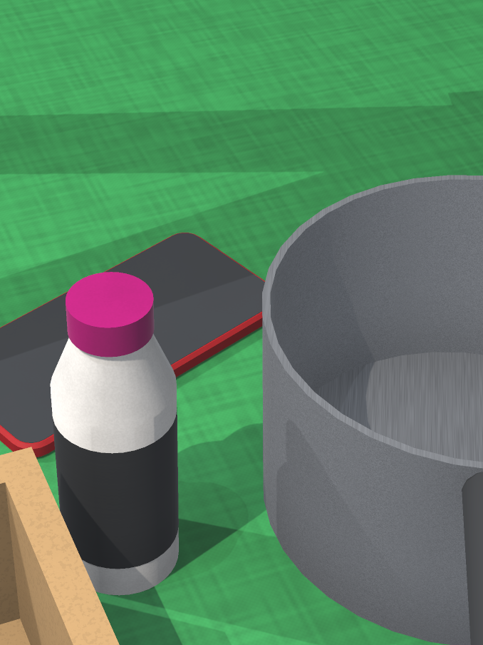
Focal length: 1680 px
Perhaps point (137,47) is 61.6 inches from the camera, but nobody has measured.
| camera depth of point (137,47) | 37.1 inches. |
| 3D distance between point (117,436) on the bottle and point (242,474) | 4.5 inches. |
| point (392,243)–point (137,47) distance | 11.8 inches. |
